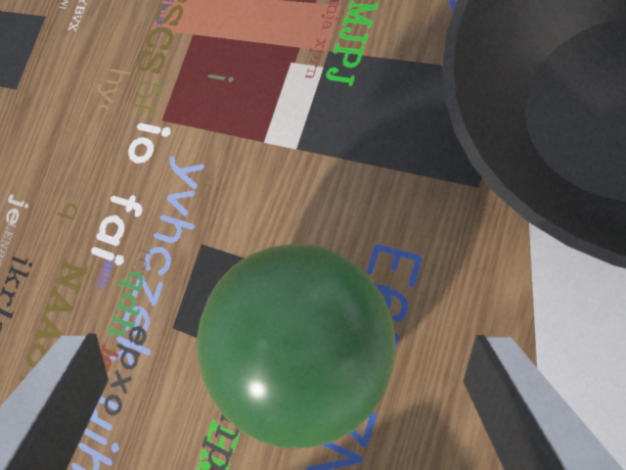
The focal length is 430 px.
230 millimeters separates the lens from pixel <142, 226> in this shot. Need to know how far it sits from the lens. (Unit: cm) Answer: 23 centimeters
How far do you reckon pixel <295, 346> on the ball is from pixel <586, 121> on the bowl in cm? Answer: 15.2 centimeters
